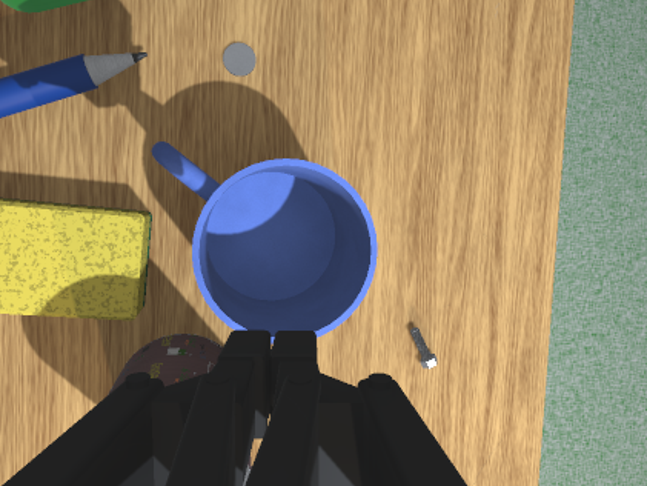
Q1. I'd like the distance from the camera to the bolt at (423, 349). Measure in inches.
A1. 12.4 inches.

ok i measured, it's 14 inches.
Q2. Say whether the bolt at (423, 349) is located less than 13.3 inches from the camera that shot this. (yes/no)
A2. No.

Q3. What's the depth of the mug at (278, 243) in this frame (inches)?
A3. 13 inches.

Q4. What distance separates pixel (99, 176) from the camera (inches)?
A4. 12.2 inches.

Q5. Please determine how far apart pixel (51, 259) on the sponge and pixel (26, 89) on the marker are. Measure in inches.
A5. 3.9 inches.

